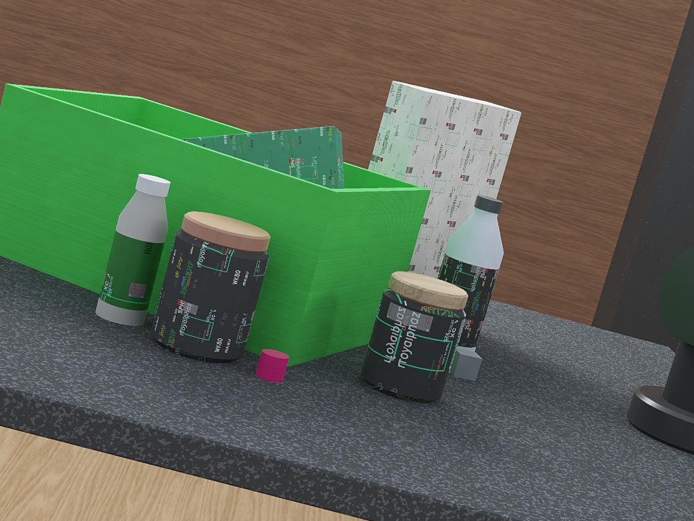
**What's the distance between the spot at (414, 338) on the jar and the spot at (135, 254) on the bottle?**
0.27 m

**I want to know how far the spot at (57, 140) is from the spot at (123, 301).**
0.21 m

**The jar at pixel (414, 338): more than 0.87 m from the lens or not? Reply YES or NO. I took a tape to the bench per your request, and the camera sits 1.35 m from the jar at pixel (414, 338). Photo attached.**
YES

